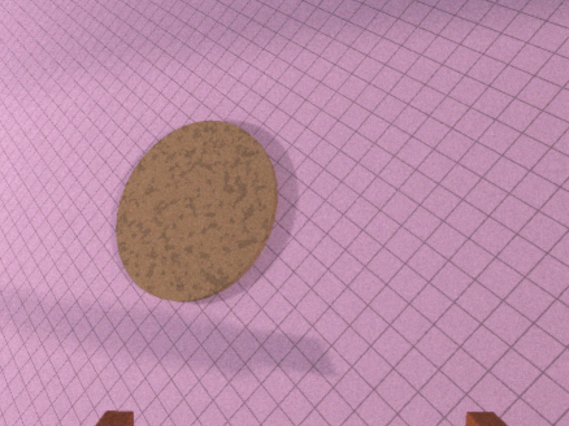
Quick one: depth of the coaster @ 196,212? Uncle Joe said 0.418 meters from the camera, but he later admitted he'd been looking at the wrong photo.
Close to 0.18 meters.

